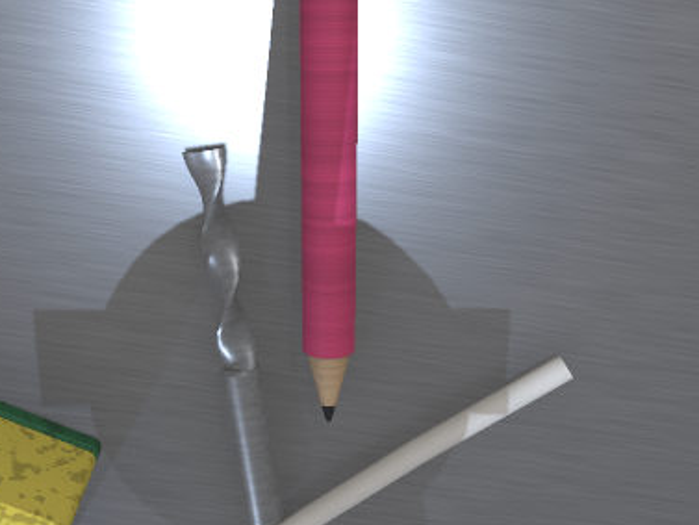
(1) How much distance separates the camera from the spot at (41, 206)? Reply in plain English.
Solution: I'd estimate 210 millimeters.
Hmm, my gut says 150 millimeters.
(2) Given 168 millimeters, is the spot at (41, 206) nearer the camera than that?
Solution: No
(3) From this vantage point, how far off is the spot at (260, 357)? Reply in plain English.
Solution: About 225 millimeters from the camera.
